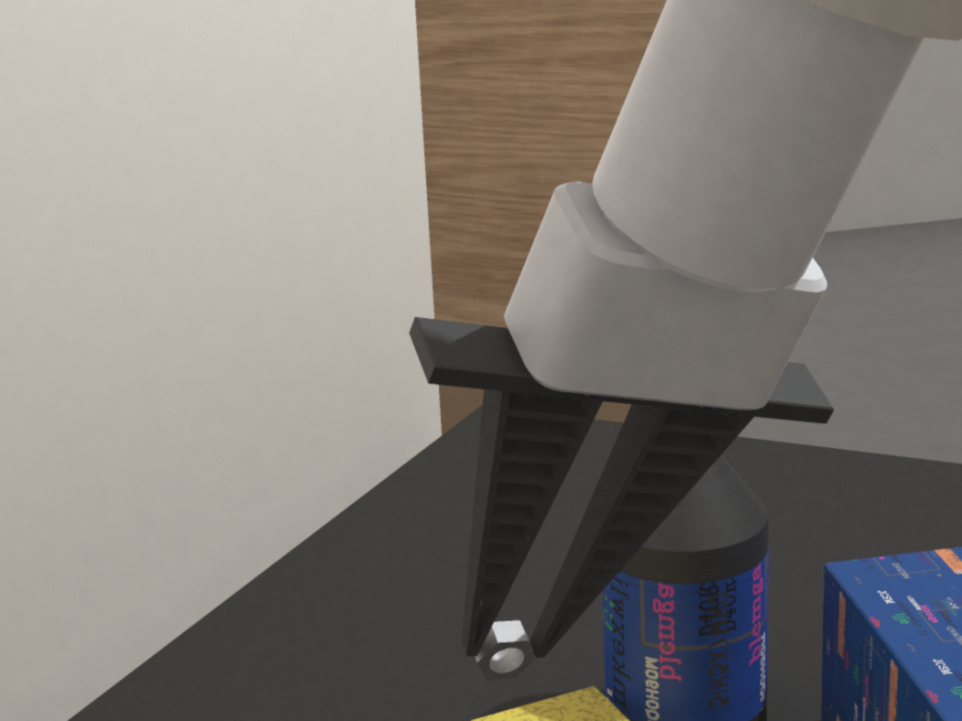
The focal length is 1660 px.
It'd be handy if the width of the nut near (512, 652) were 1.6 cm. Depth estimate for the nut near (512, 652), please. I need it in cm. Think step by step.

True size ≈ 1.6 cm
Edge pixels: (477, 662), (528, 639)
Apparent size = √((528 - 477)² + (662 - 639)²) = 56 px
Depth = focal length · true size / apparent size = 1660 · 1.6 / 56 = 47.4 cm
